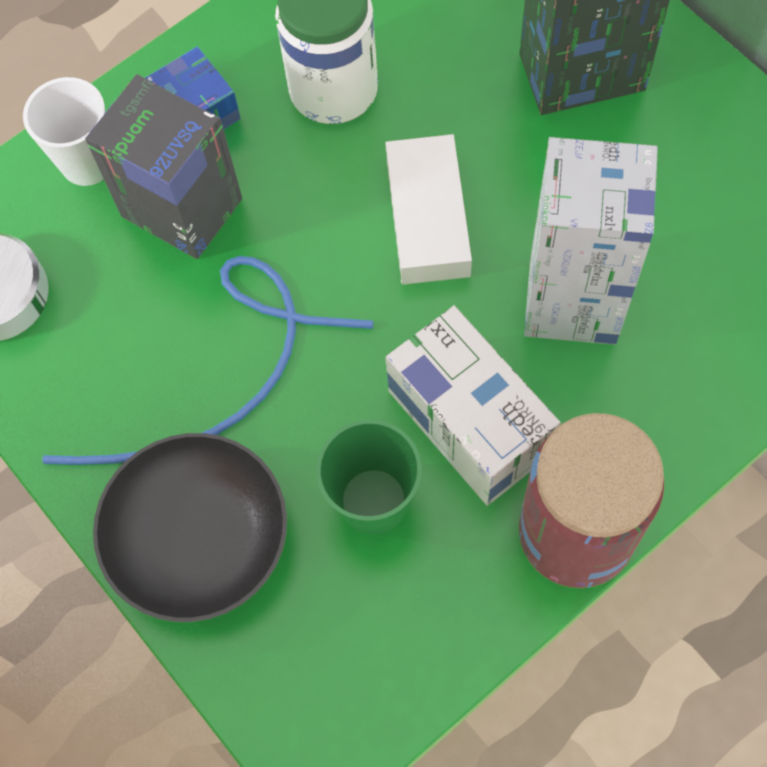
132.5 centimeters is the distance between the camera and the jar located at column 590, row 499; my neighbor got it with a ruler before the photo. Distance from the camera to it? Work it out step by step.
Distance = 132.5 cm, as given
Answer: 132.5 cm
